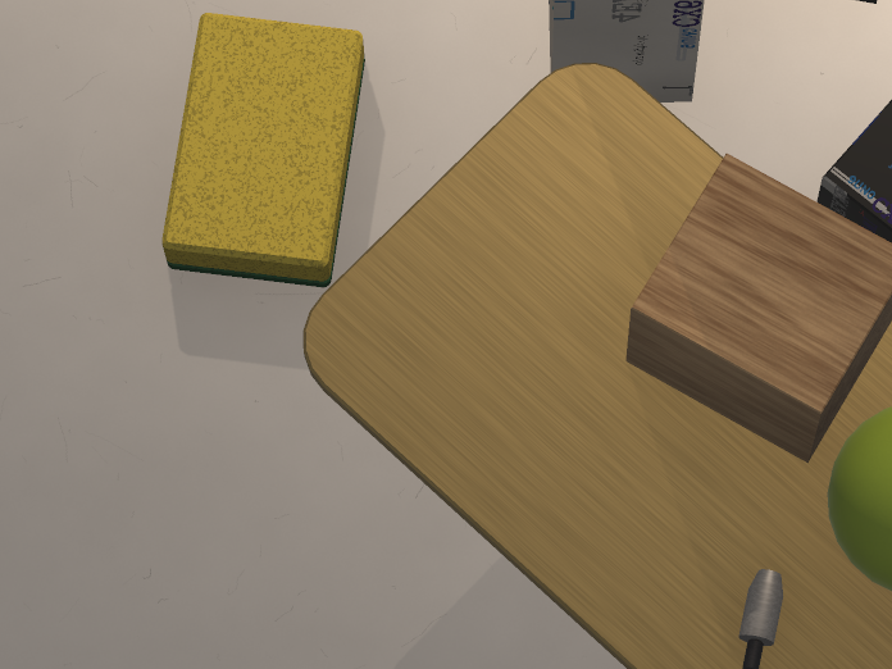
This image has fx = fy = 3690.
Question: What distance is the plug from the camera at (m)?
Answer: About 1.23 metres from the camera.

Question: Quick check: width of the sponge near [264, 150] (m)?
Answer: 0.06 metres, roughly.

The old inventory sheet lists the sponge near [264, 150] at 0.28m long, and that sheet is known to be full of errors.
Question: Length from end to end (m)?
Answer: Somewhere around 0.1 metres.

